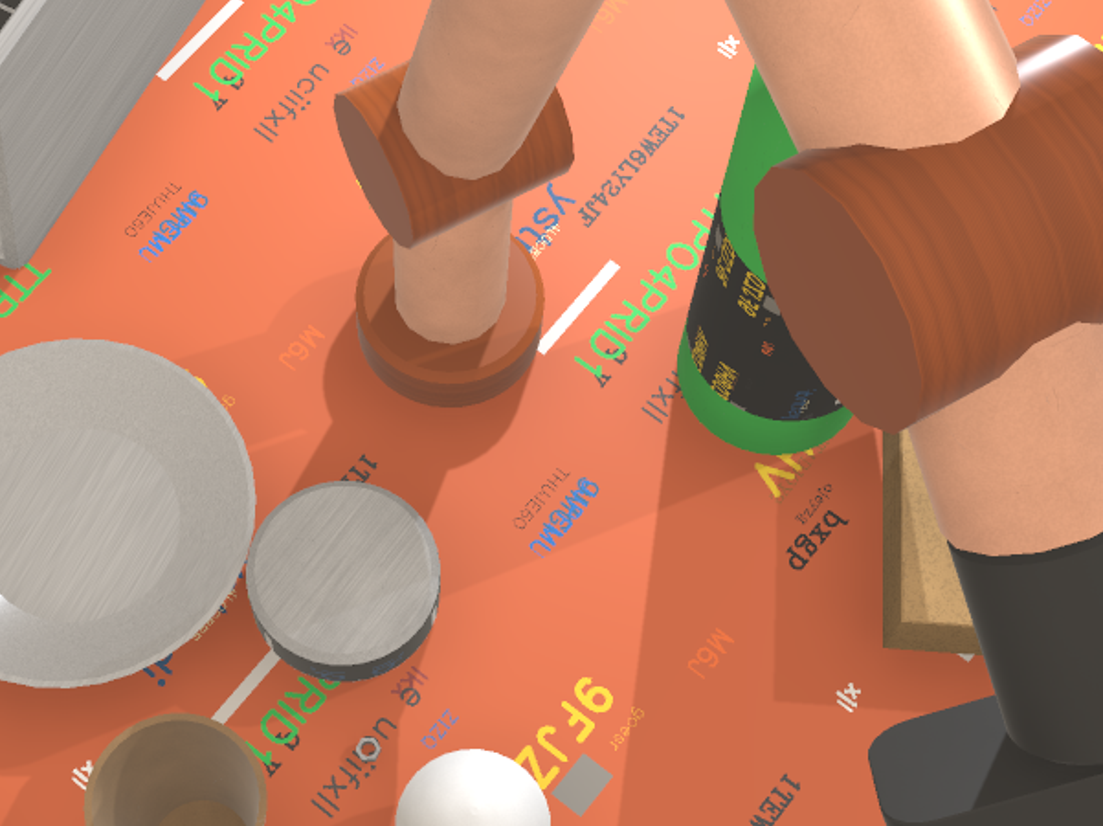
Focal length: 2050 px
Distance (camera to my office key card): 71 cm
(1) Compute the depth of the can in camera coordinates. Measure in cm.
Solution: I'd estimate 88.8 cm.
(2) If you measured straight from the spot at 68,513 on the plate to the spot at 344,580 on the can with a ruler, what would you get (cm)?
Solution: Somewhere around 13.8 cm.
